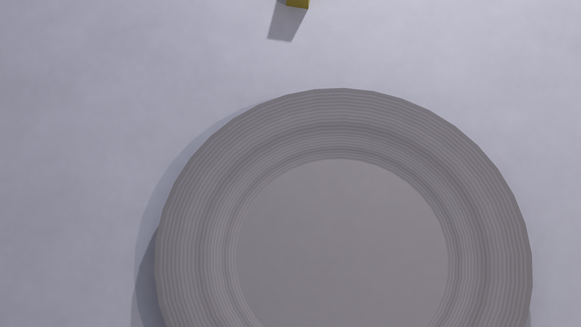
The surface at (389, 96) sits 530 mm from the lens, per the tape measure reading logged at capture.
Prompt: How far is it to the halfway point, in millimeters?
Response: 265 mm

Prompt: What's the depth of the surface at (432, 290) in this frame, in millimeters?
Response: About 476 mm

